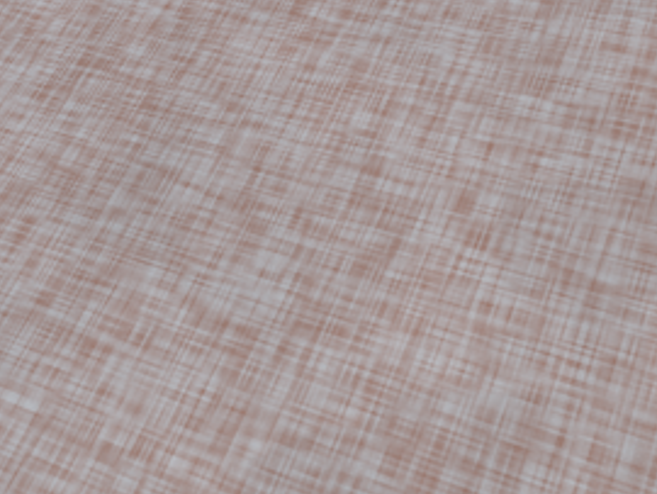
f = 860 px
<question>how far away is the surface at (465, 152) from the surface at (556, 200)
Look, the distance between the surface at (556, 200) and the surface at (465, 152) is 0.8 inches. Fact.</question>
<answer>0.8 inches</answer>
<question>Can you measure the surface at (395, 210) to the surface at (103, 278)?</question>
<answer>2.3 inches</answer>
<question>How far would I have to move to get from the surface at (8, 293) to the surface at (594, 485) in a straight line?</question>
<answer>4.6 inches</answer>
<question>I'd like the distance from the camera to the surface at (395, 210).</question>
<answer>6.3 inches</answer>
